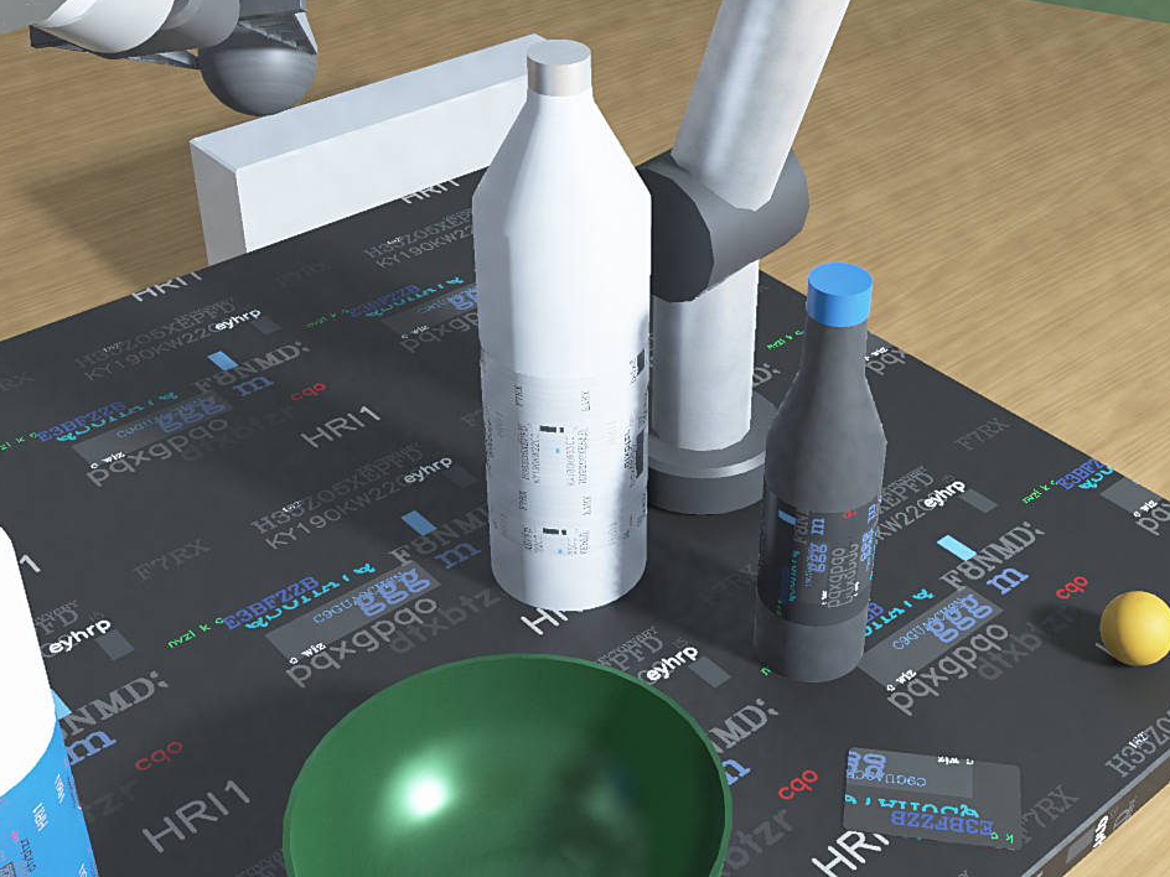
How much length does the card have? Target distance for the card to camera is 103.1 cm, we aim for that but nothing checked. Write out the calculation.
Distance ≈ 83.6 cm
Opposite edges: (847, 789), (1021, 808)
Span in pixels = sqrt((1021 - 847)^2 + (808 - 789)^2) = 175 px
Focal length ≈ 1700 px
Physical span = distance * span in pixels / focal length = 83.6 * 175 / 1700 = 8.6 cm
